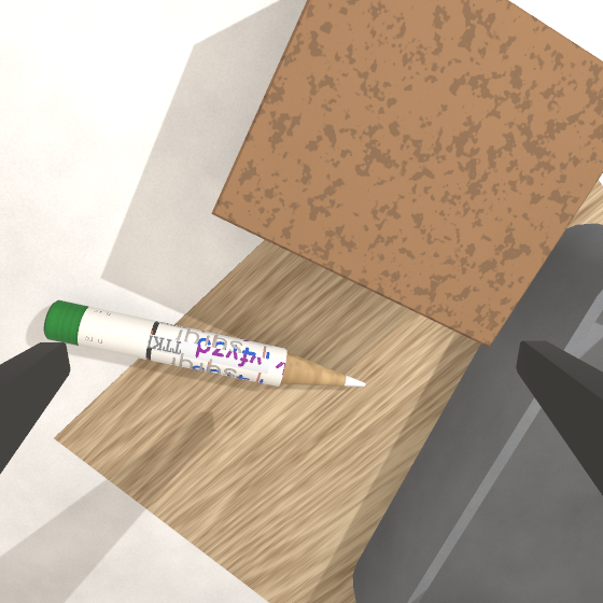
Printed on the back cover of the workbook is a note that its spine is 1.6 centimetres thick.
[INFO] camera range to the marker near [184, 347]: 20.3 centimetres
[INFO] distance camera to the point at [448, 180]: 14.4 centimetres
